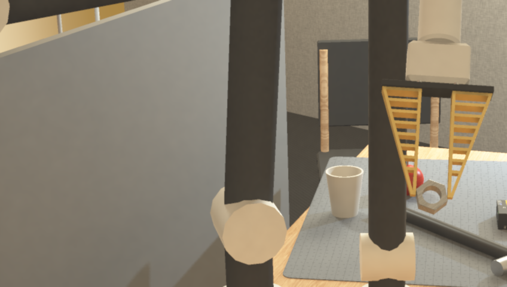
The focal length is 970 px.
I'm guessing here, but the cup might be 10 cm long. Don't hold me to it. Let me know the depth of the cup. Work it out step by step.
Physical span ≈ 10.2 cm
Edge pixels: (344, 165), (344, 217)
Apparent span = 217 - 165 = 52 px
Distance = focal length * physical span / apparent span = 970 * 10.2 / 52 = 190.3 cm
